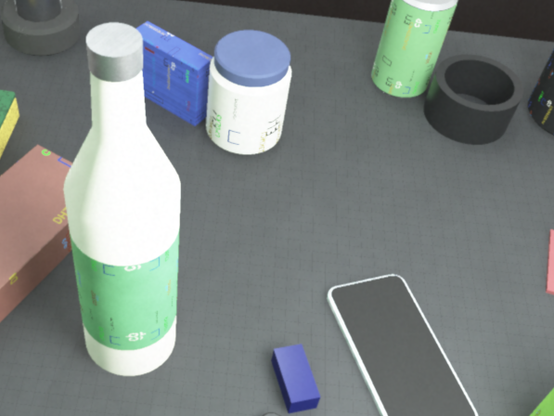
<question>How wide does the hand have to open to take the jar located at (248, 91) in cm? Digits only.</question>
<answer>7.7</answer>
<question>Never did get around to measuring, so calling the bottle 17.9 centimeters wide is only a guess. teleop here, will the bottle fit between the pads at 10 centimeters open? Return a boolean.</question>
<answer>True</answer>
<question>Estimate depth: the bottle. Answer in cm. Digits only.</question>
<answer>46.7</answer>
